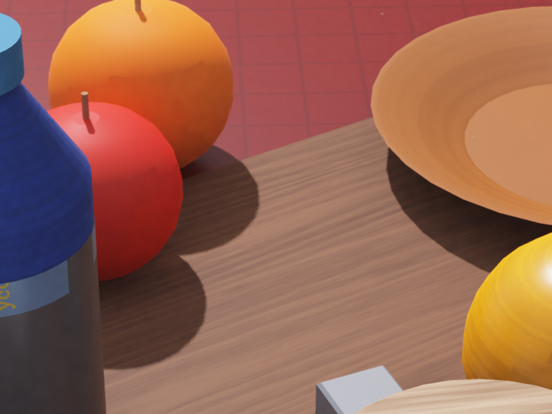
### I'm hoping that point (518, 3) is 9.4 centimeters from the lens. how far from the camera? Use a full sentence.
Relative to the camera, point (518, 3) sits at a depth of 86.8 centimeters.

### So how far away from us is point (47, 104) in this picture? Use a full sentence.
Point (47, 104) sits 78.6 centimeters from the camera.

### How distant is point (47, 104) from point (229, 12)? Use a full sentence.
Between point (229, 12) and point (47, 104), the distance is 11.6 centimeters.

